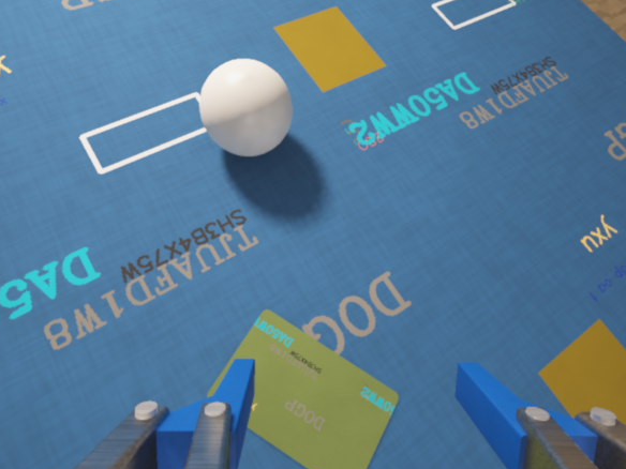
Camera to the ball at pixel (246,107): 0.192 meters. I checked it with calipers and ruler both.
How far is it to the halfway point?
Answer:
Going by the figure you gave, it's 0.096 meters.
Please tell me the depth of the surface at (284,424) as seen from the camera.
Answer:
0.181 meters.
